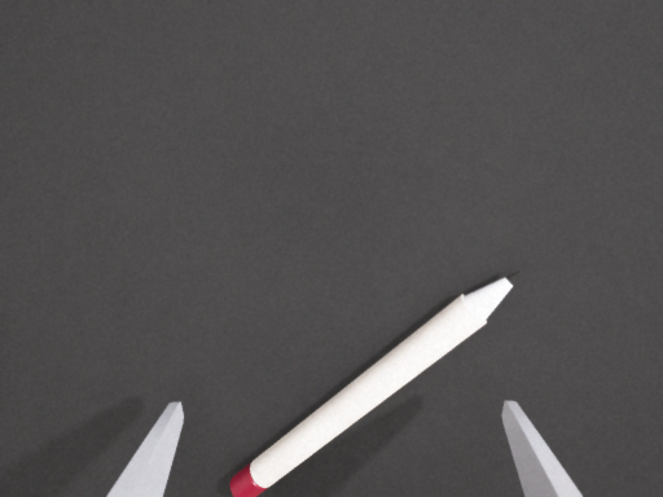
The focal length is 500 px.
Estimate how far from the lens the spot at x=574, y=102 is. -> 10.6 centimetres.
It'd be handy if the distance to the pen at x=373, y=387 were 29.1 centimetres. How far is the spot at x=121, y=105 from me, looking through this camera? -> 10.8 centimetres.
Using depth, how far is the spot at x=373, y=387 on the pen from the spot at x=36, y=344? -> 9.3 centimetres.
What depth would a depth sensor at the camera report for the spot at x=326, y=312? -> 13.1 centimetres.
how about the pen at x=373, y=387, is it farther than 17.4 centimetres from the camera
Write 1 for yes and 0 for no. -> 0
